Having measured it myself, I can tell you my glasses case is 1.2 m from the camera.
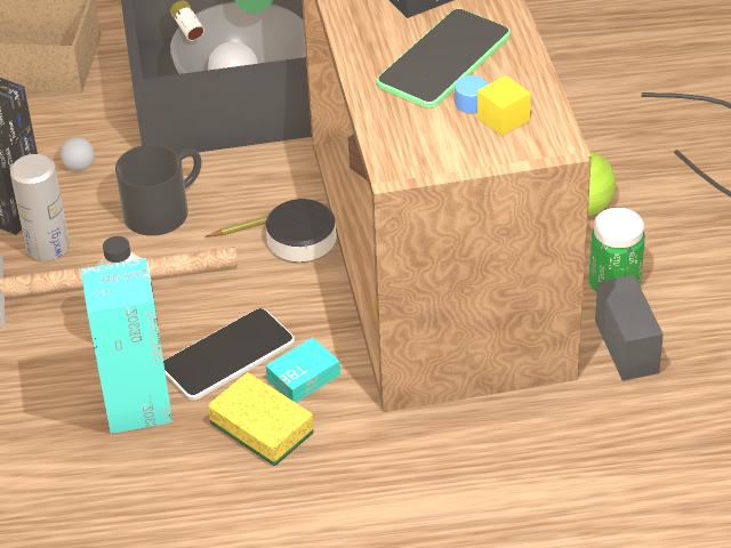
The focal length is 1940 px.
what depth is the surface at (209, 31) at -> 2.62 m.
